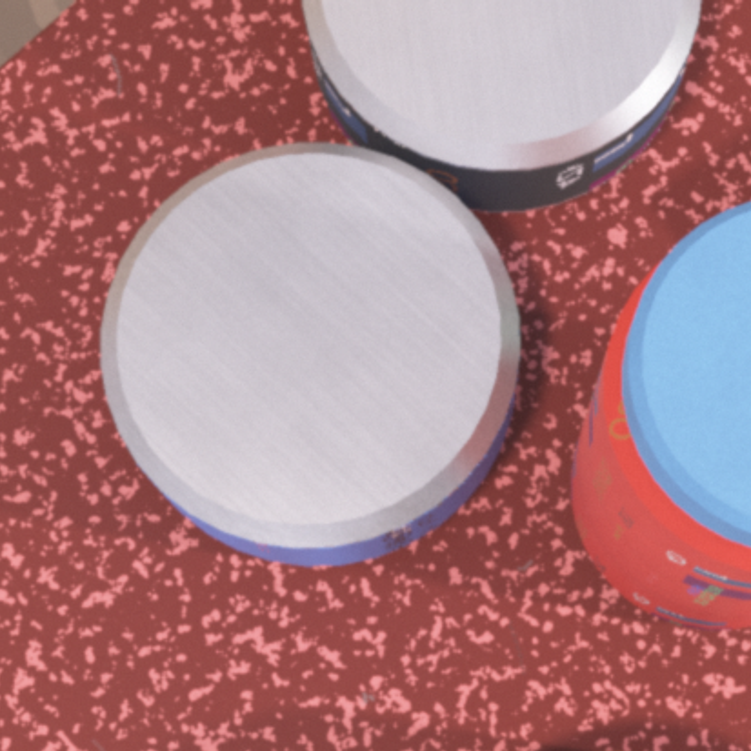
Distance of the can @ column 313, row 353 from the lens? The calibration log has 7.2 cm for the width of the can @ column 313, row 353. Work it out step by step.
Real size ≈ 7.2 cm (as stated)
Edges: (100, 353), (519, 353)
Size in the image = 519 − 100 = 419 px
Focal length ≈ 1760 px
Distance from the camera = focal length × real size / size in the image = 1760 × 7.2 / 419 = 30.2 cm
